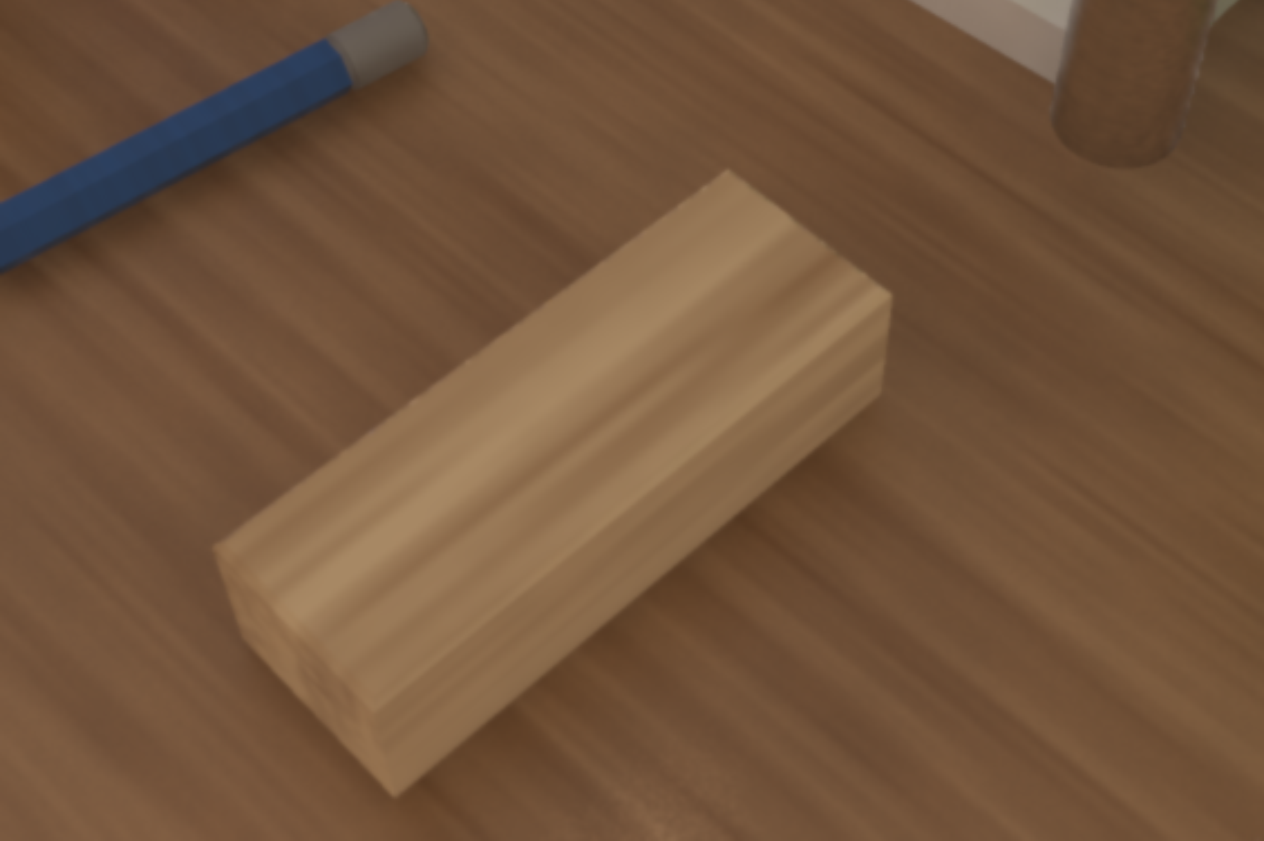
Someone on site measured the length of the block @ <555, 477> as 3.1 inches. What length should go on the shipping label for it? 3.1 inches
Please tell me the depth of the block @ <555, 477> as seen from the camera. 9.2 inches
